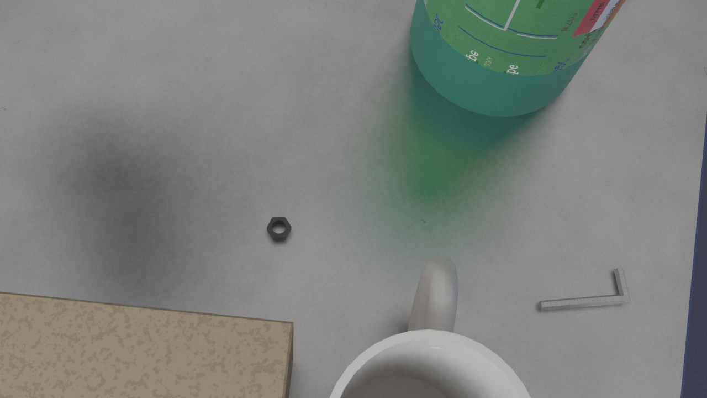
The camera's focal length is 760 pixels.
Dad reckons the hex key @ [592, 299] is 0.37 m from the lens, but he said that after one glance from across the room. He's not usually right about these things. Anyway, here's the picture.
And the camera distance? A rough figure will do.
0.34 m
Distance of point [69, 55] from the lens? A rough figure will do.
0.37 m
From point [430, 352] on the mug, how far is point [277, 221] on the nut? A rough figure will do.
0.11 m
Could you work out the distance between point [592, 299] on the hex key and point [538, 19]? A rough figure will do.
0.13 m
